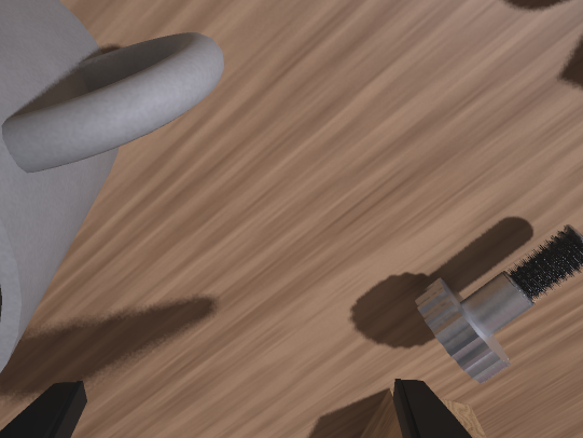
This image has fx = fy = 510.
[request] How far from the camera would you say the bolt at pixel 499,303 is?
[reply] I'd estimate 17.8 cm.
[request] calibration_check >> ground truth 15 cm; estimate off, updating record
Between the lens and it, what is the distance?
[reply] The answer is 15 cm.
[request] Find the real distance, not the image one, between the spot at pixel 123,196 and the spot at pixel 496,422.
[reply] 16.9 cm
